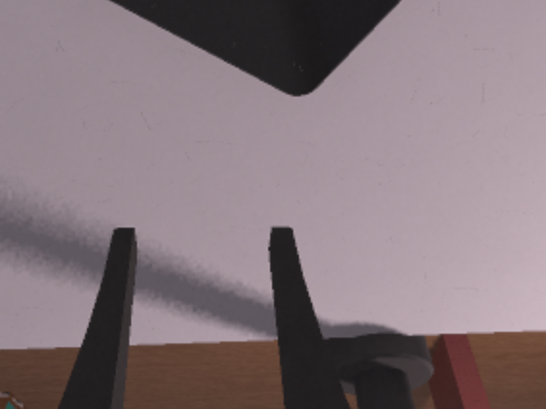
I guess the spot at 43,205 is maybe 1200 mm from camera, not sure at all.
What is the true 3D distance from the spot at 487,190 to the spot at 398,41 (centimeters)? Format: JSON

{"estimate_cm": 12.6}

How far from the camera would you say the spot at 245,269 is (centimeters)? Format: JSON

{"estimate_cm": 38.4}

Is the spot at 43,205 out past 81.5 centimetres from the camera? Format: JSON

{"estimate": false}

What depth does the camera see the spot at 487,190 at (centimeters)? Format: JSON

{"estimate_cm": 33.1}

